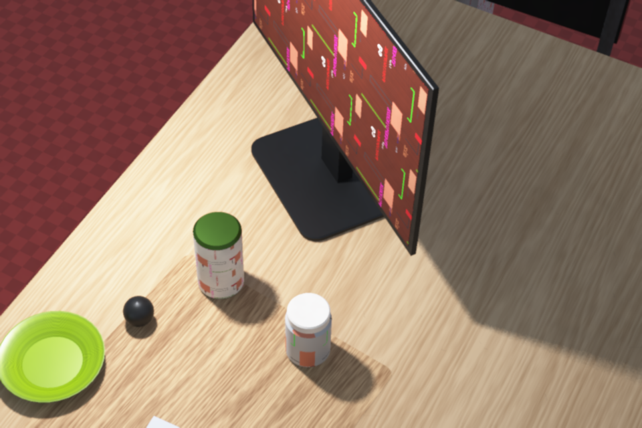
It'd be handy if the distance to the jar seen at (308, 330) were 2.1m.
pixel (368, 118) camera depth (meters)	1.6
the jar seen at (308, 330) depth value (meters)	1.5
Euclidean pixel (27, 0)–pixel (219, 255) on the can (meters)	1.9
